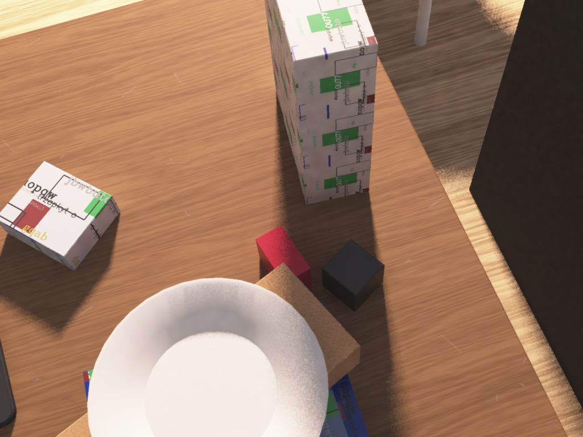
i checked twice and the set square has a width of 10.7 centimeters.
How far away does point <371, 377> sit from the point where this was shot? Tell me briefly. Roughly 61.8 centimeters from the viewpoint.
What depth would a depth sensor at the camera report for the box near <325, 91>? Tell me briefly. The camera is 55.8 centimeters from the box near <325, 91>.
